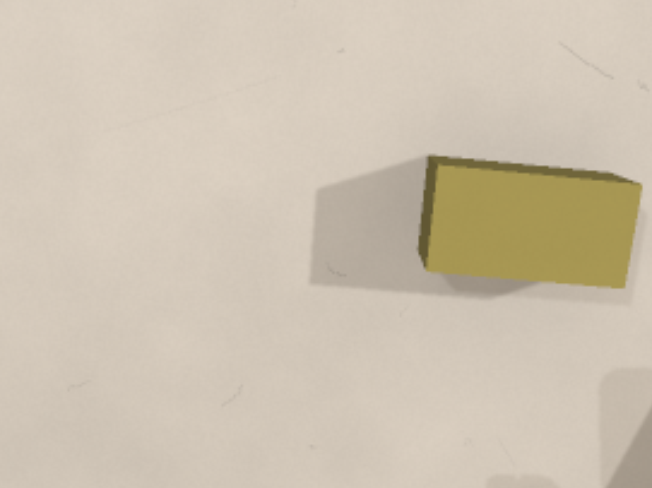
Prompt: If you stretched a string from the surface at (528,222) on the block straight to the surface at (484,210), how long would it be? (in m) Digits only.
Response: 0.009

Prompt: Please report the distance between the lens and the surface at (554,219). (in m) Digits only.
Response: 0.167

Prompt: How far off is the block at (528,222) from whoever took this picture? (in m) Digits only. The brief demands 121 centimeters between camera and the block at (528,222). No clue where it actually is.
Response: 0.167

